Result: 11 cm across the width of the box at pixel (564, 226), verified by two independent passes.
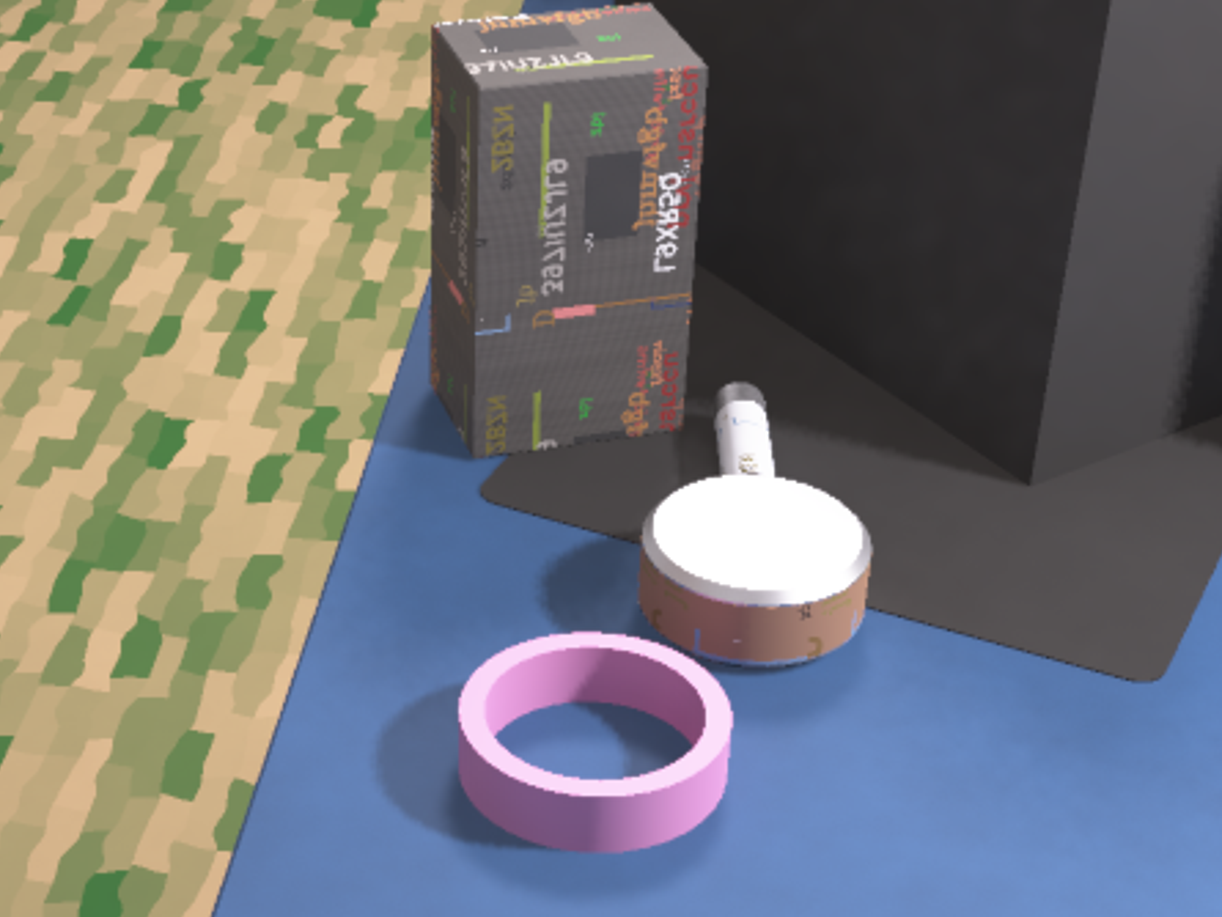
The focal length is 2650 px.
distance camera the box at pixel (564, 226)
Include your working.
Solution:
Real size ≈ 11.0 cm (given)
Opposite edges: (432, 230), (696, 230)
Apparent size = 696 − 432 = 264 px
Depth = focal length × real size / apparent size = 2650 × 11.0 / 264 = 110.4 cm
